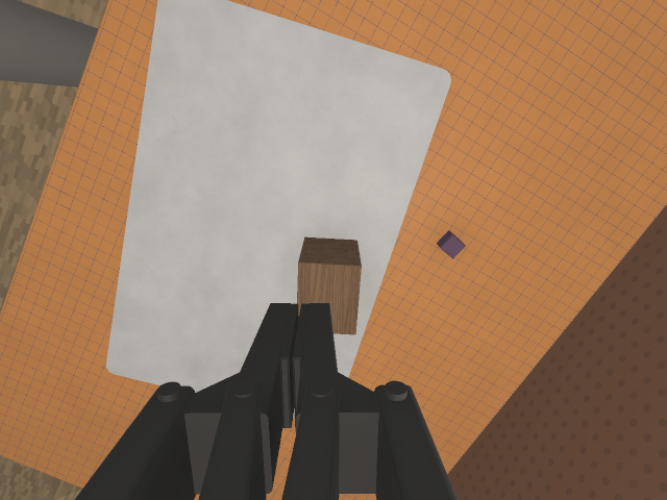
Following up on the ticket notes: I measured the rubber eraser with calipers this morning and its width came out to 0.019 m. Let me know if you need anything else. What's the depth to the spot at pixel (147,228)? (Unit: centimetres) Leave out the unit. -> 49.9
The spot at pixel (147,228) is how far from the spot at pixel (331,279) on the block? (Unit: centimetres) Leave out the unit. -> 23.6
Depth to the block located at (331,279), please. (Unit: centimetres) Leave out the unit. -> 42.1
